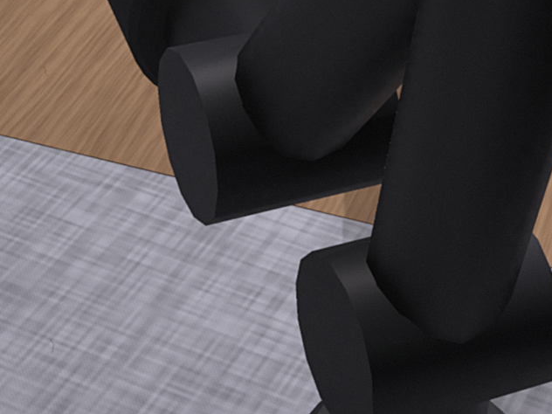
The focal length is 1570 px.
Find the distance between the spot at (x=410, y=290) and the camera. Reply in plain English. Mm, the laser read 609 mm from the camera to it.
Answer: Measured from the camera, the spot at (x=410, y=290) is 609 mm away.
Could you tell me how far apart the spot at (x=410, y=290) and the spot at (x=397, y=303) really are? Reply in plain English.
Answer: The segment joining the spot at (x=410, y=290) and the spot at (x=397, y=303) has a length of 12 mm.
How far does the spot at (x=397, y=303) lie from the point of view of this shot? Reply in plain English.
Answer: The spot at (x=397, y=303) has a depth from the camera of 619 mm.
